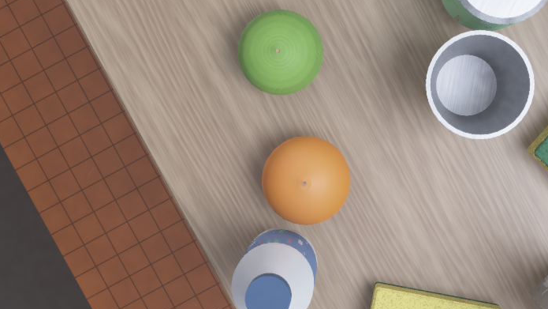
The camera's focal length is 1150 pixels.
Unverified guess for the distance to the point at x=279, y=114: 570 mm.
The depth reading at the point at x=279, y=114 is 908 mm.
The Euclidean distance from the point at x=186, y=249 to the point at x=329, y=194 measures 833 mm.
